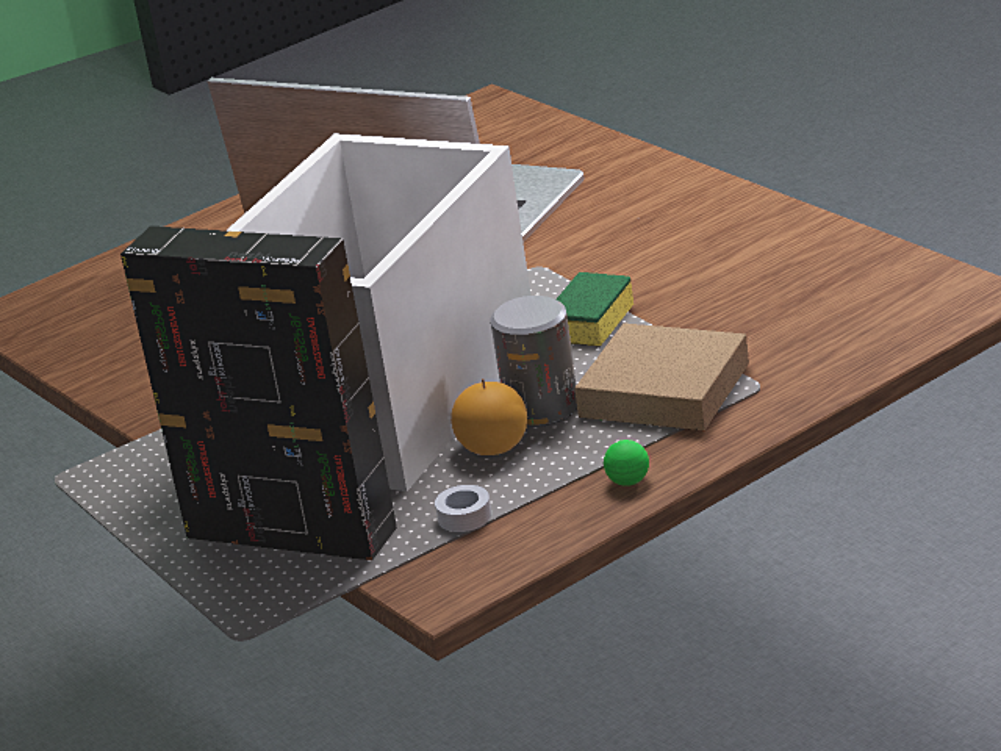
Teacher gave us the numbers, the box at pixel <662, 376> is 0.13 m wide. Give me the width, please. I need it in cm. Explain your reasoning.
Real size = 13.0 cm (given)
There's nothing to calculate: the width is 13.0 cm.
